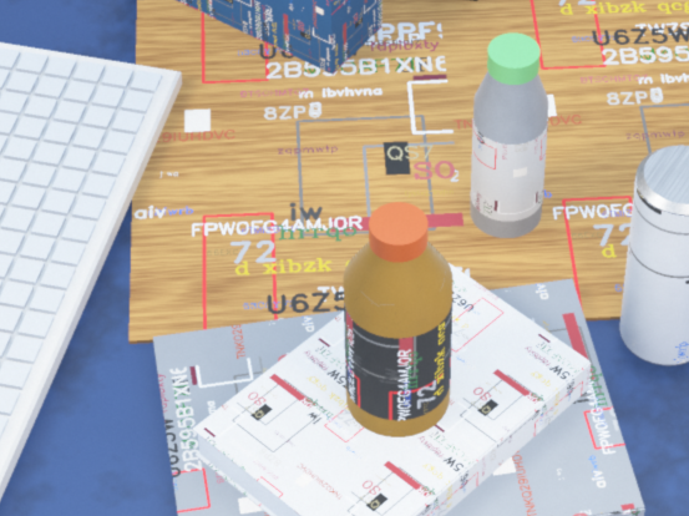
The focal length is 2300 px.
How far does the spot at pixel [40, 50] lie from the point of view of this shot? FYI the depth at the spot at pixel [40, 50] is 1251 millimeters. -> 1251 millimeters.
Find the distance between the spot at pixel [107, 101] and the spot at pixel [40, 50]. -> 58 millimeters.
